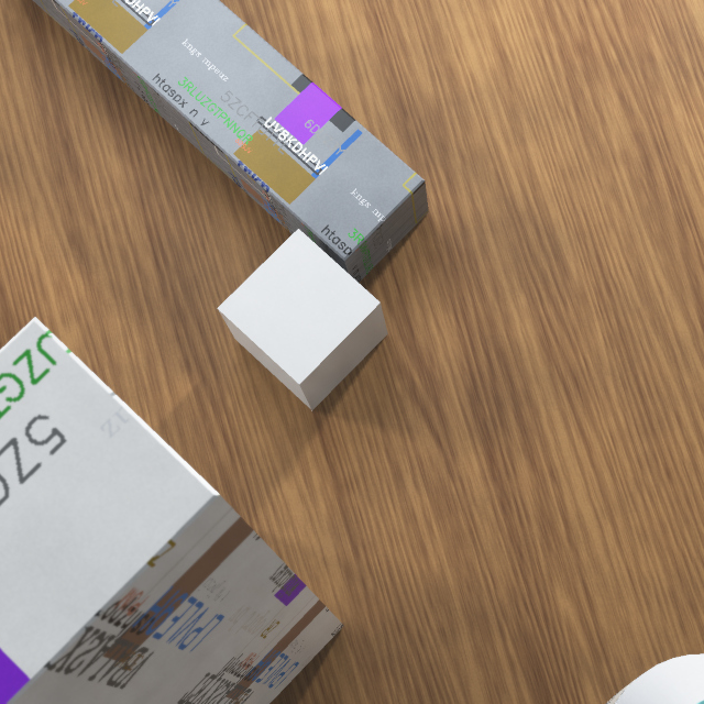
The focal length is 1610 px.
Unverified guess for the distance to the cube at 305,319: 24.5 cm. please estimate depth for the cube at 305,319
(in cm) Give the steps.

Actual size ≈ 5.5 cm
Endpoints: (257, 271), (354, 366)
Apparent size = √((354 − 257)² + (366 − 271)²) = 136 px
Distance = focal length × actual size ÷ apparent size = 1610 × 5.5 ÷ 136 = 65.1 cm
